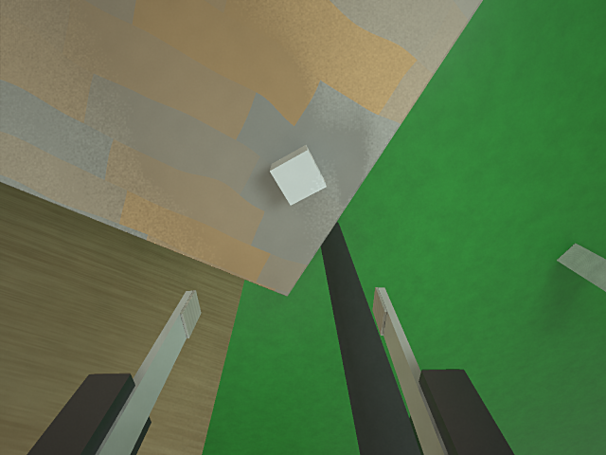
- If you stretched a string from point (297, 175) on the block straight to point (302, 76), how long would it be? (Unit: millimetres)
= 62
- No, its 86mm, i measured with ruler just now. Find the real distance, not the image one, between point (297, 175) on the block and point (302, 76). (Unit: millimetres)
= 86
